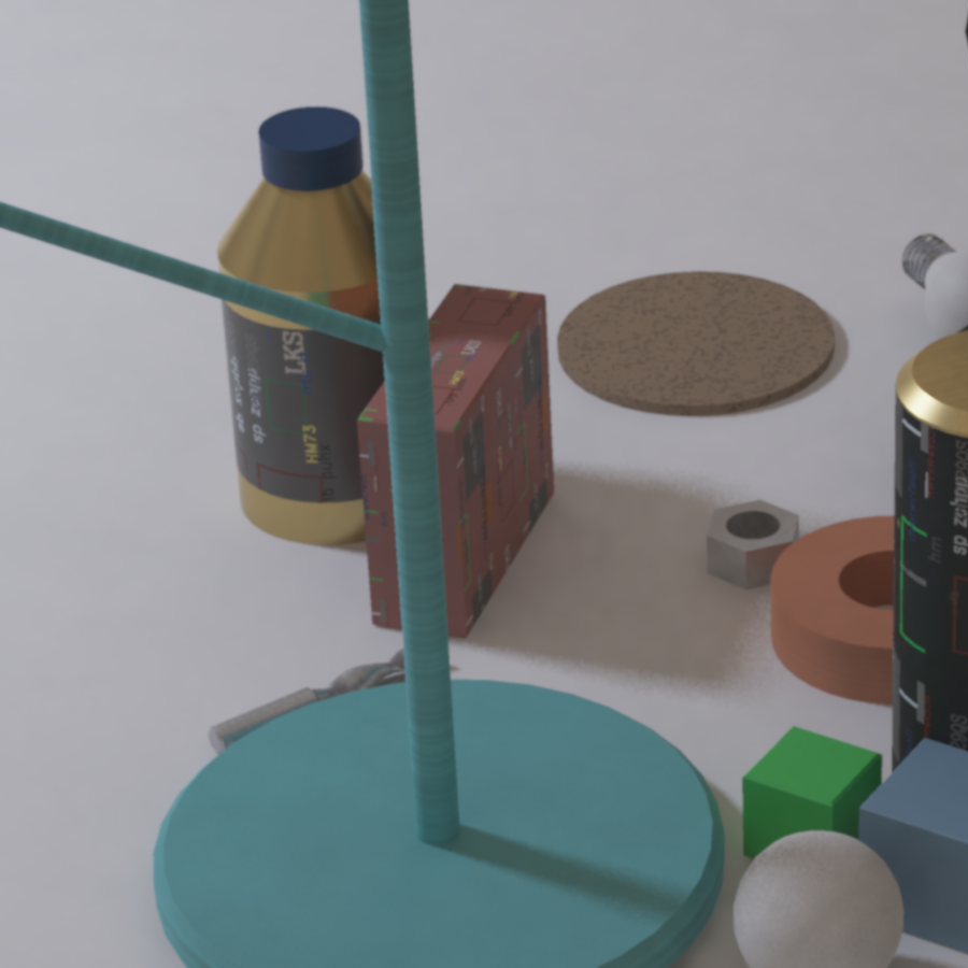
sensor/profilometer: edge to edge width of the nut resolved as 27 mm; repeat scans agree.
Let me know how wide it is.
27 mm
